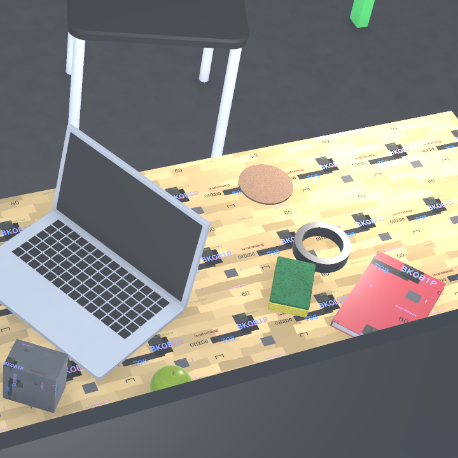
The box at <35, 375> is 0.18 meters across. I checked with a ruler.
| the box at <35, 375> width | 0.18 meters. |
